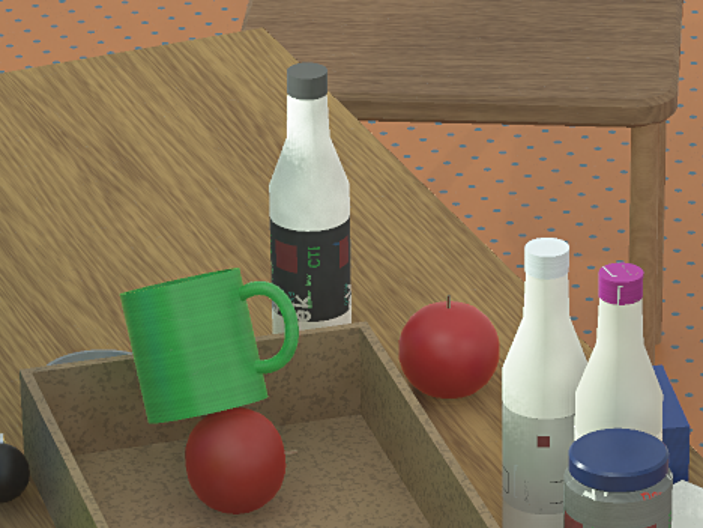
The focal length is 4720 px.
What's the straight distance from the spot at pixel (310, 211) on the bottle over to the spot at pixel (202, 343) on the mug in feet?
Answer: 0.7
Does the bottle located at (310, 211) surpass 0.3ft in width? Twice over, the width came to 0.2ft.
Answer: No.
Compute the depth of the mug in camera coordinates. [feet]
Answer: 11.2
